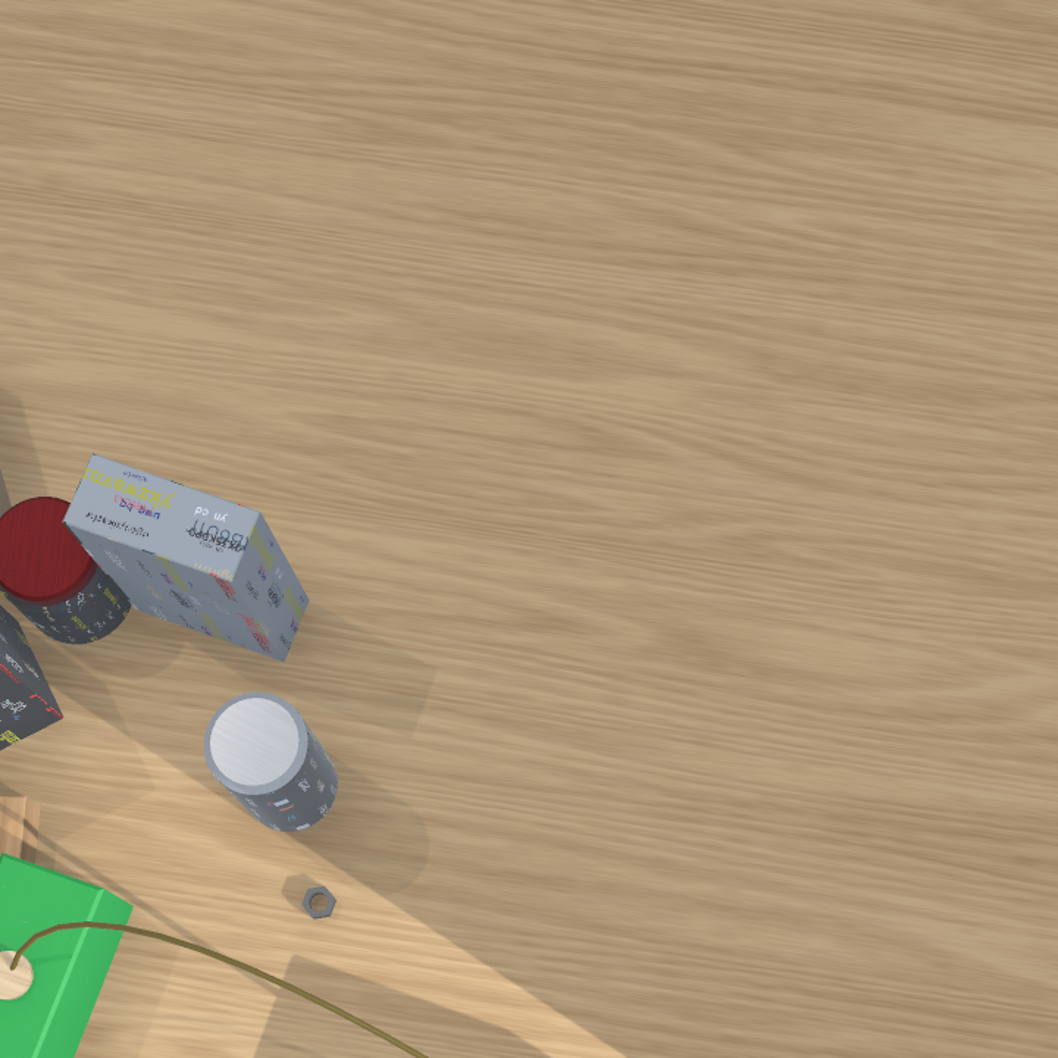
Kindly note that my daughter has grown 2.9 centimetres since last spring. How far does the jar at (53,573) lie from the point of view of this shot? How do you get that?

True size ≈ 4.7 cm
Opposite edges: (10, 601), (86, 554)
Apparent size = √((86 − 10)² + (601 − 554)²) = 89 px
Focal length ≈ 2520 px
Distance = focal length × true size / apparent size = 2520 × 4.7 / 89 = 133.1 cm
